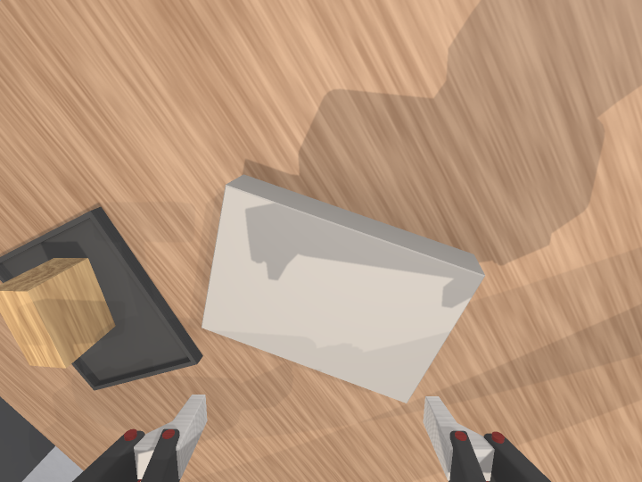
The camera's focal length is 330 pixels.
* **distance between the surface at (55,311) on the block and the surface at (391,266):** 27cm
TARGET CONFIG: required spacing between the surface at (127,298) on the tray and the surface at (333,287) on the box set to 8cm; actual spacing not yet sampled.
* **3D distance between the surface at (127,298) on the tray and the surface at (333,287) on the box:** 20cm
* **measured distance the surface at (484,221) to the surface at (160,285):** 27cm
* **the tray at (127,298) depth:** 31cm
